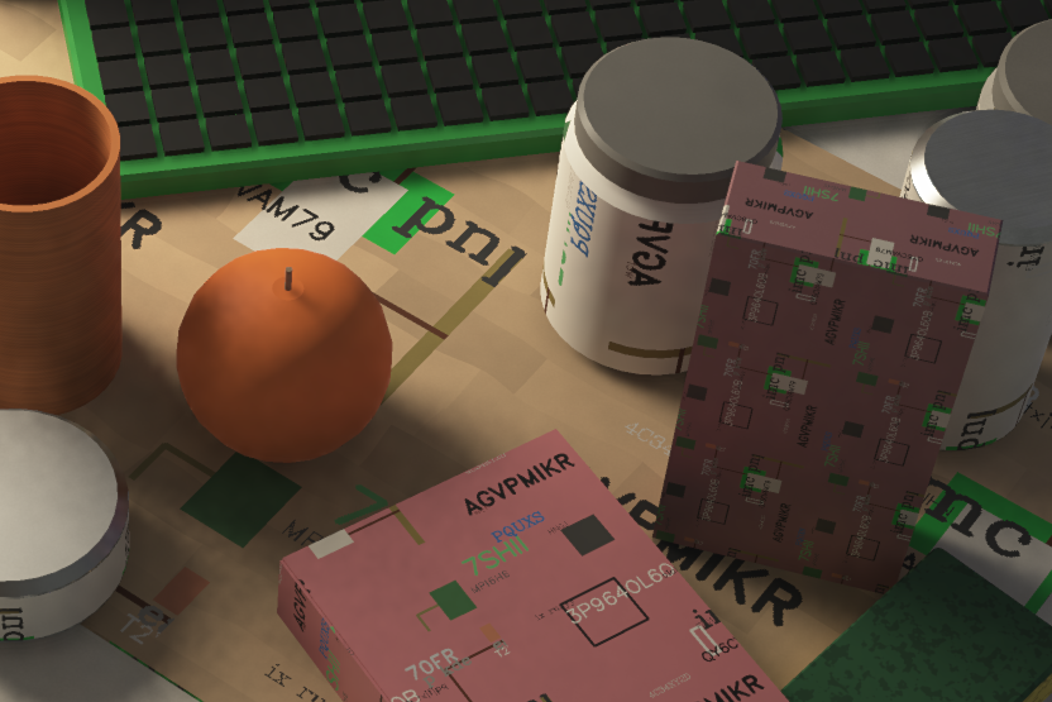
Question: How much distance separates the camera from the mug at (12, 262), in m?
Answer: 1.083 m.

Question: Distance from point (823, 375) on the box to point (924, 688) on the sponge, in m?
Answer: 0.116 m.

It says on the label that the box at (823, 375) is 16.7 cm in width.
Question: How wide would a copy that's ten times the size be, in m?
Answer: 1.67 m.

